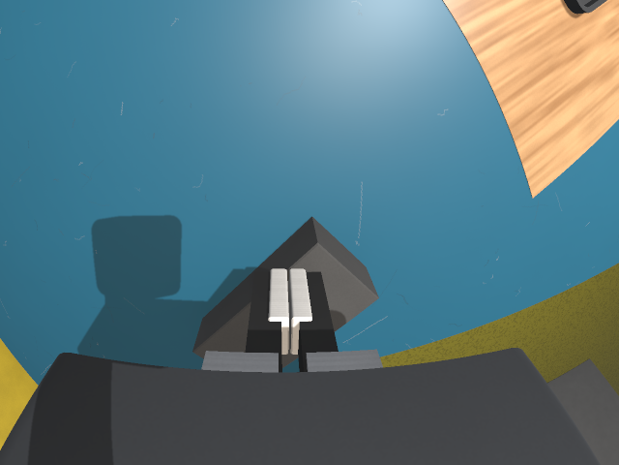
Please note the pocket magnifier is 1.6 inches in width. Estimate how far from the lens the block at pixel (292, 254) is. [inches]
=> 5.6 inches
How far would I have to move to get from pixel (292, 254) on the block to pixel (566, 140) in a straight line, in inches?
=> 7 inches
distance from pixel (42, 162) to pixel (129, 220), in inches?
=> 2.5 inches
